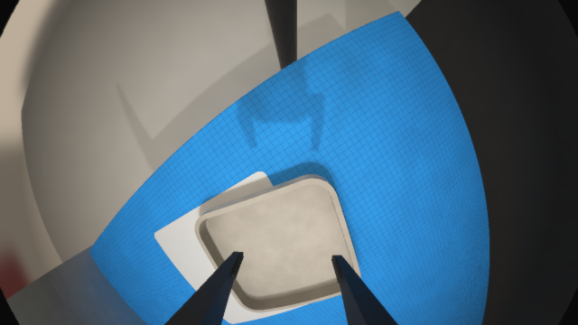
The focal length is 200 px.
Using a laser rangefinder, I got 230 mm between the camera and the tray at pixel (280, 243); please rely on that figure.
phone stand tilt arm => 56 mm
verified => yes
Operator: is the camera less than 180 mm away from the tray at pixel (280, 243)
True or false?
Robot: False.
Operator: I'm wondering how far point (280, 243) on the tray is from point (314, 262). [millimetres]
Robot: 54 mm.
